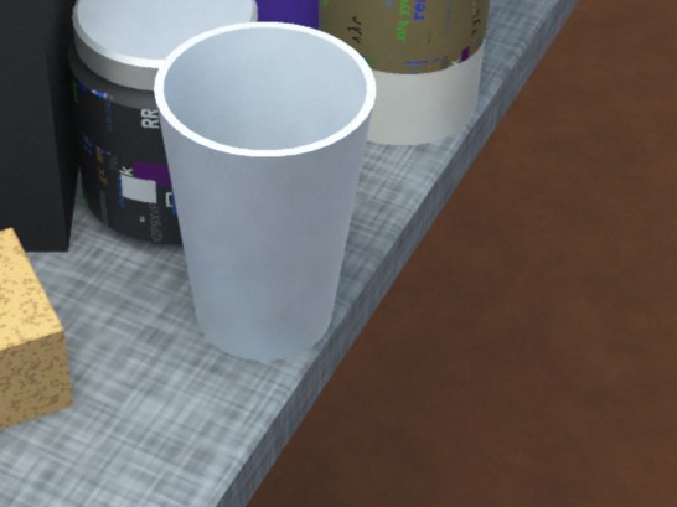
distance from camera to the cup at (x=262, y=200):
52.3 centimetres.
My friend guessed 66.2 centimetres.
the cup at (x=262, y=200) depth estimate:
52.3 centimetres.
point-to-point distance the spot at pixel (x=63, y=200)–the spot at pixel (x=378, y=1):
15.6 centimetres.
